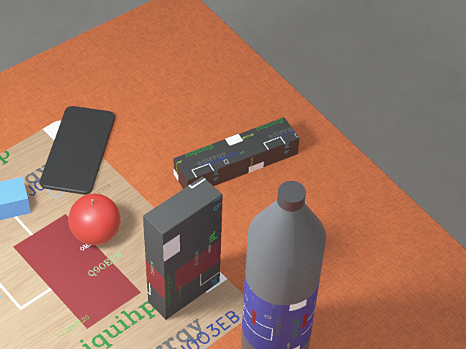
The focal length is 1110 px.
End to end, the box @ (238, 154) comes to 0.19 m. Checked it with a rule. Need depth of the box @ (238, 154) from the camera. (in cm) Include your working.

Physical size = 19.0 cm (as stated)
Opposite edges: (176, 178), (296, 133)
Size in pixels = √((296 - 176)² + (178 - 133)²) = 128 px
Depth = focal length · physical size / size in pixels = 1110 · 19.0 / 128 = 164.8 cm
